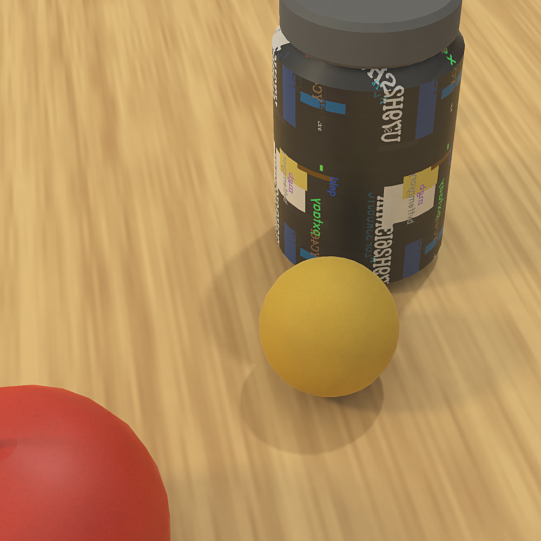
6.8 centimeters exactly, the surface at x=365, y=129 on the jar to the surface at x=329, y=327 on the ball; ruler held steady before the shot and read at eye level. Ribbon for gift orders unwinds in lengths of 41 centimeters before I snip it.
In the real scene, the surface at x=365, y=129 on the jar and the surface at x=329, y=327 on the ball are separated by 6.8 centimeters, point to point.
